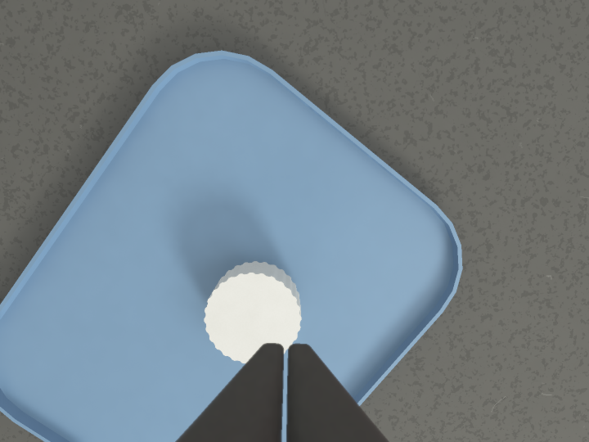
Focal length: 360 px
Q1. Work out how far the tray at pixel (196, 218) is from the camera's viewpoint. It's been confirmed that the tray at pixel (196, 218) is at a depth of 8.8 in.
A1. 8.8 in

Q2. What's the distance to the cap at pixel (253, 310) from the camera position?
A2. 8.2 in

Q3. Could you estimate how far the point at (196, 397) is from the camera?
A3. 9.6 in

